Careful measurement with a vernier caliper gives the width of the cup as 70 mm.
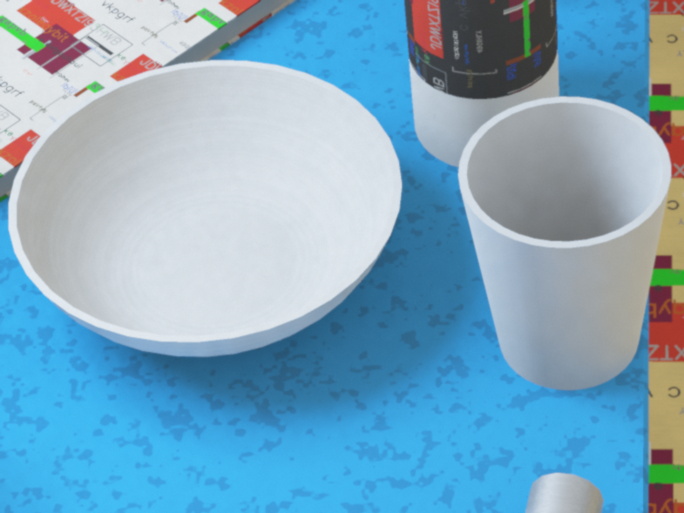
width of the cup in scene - 70 mm.
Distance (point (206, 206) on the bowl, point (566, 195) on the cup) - 157 mm.
